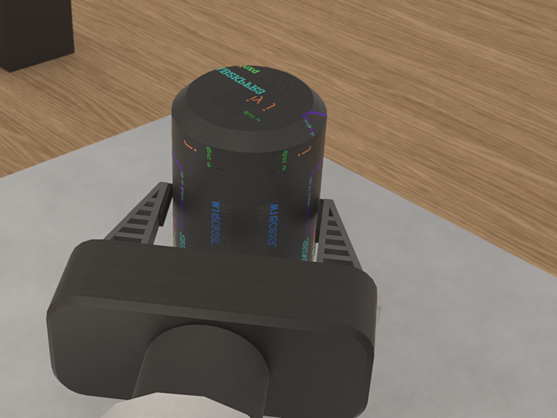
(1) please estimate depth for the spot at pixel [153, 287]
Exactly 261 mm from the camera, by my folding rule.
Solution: 261 mm.
